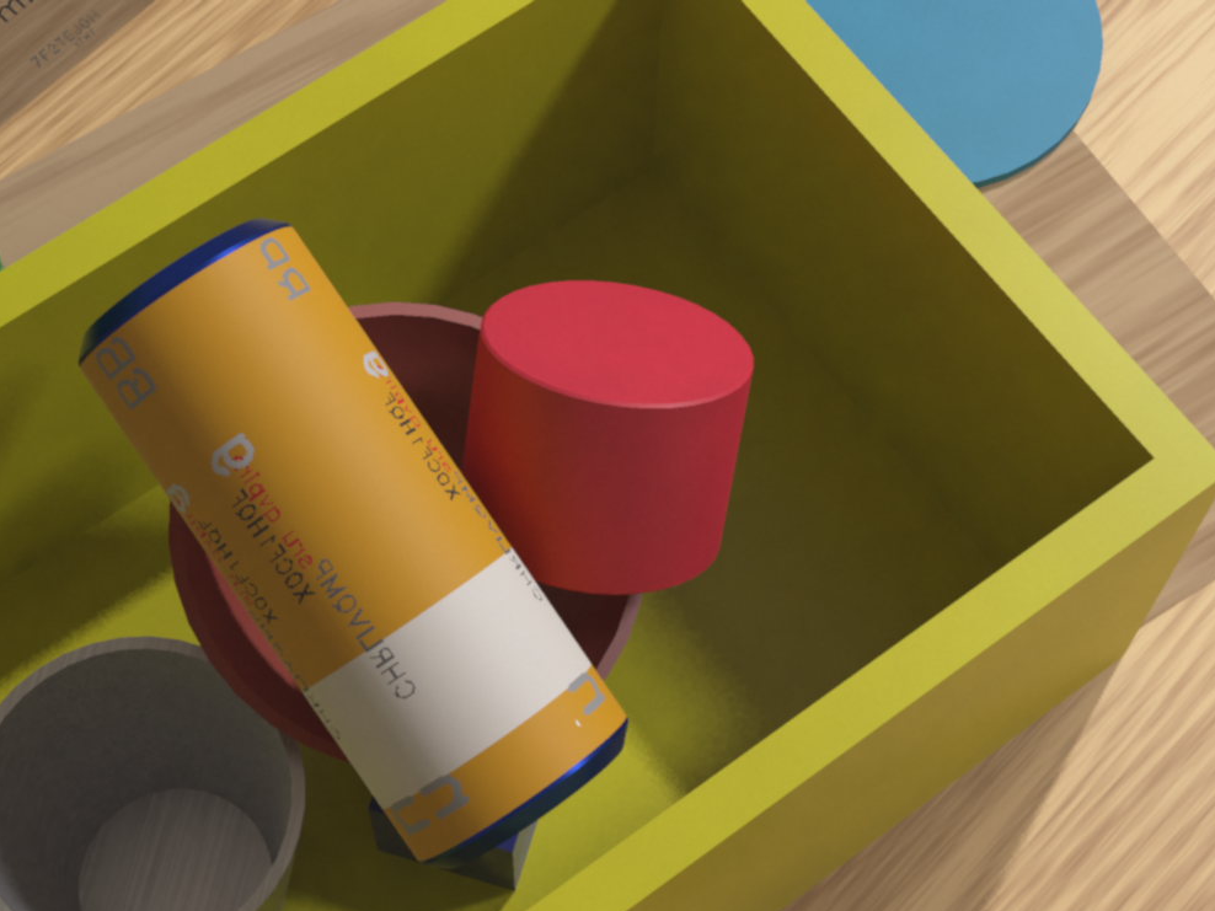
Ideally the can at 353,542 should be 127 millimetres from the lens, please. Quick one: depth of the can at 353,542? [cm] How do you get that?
Actual size: about 5.2 cm
Opposite edges: (249, 613), (458, 470)
Size in the image = sqrt((458 - 249)^2 + (613 - 470)^2) = 253 px
Focal length: about 2590 px
Distance from the camera = focal length * actual size / size in the image = 2590 * 5.2 / 253 = 53.2 cm
